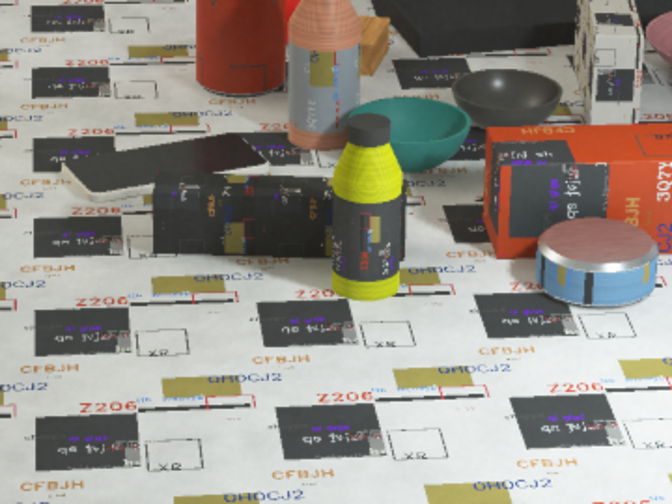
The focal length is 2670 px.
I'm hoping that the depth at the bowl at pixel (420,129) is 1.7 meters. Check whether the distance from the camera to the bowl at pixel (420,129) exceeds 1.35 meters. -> Yep.
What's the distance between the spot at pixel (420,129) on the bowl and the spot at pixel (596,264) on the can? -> 0.31 meters.
